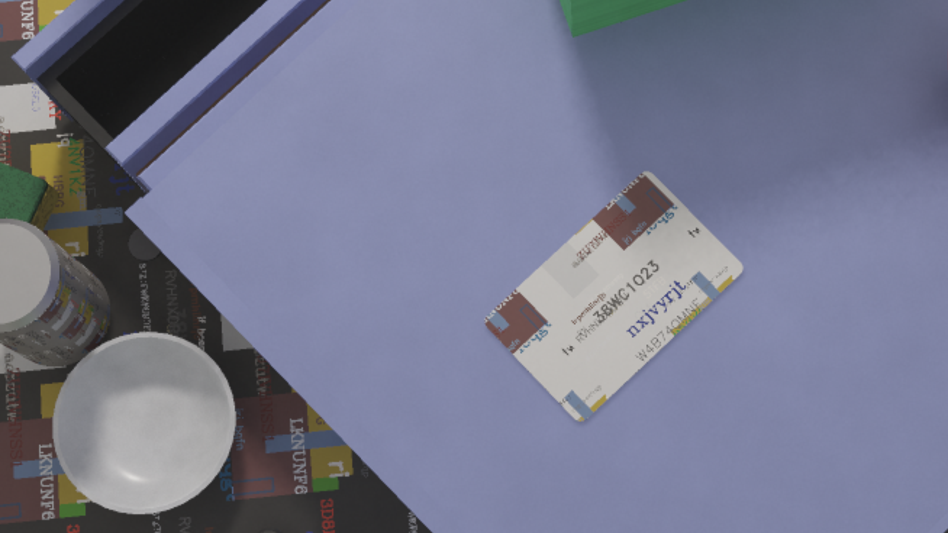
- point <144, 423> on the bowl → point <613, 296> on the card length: 21.5 in.
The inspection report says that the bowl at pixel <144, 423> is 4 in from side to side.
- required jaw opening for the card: 2 in.
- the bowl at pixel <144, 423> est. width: 4 in.
